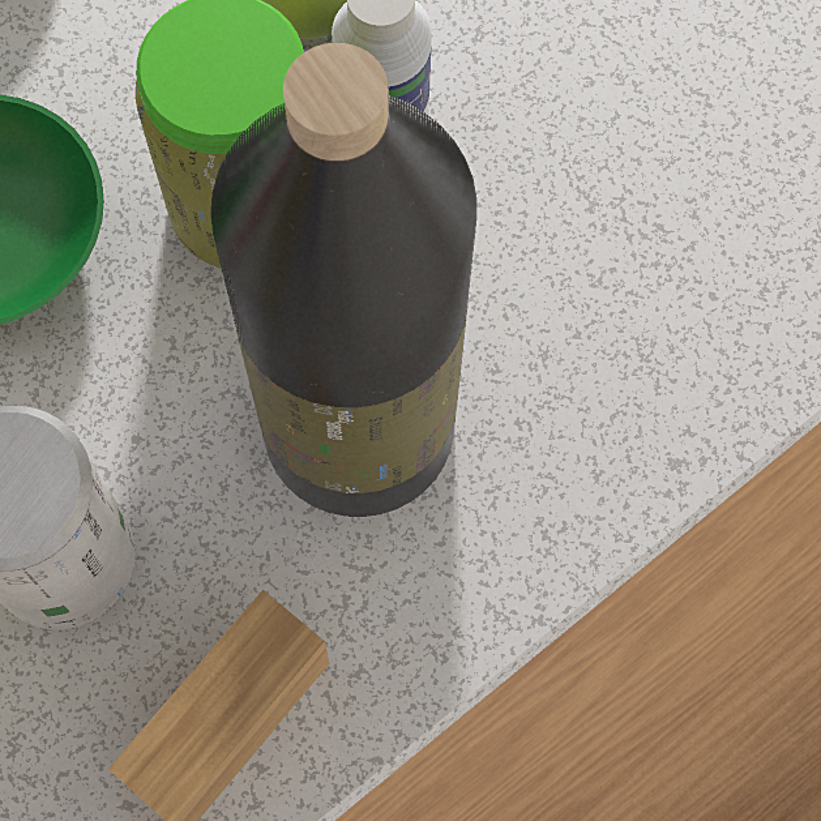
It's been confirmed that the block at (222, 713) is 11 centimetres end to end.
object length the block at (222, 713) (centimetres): 11
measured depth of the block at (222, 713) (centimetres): 79.3
